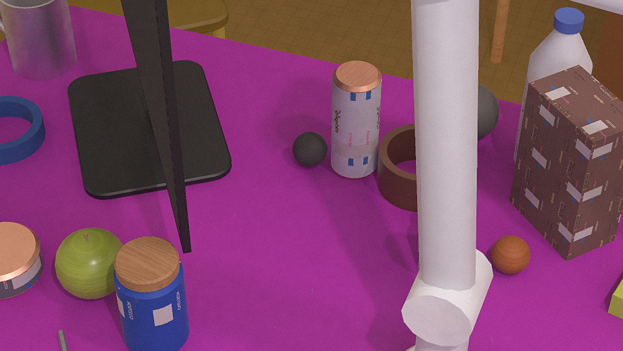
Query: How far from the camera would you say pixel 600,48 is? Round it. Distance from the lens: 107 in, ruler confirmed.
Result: 107 in
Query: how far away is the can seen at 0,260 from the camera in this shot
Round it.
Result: 48 in
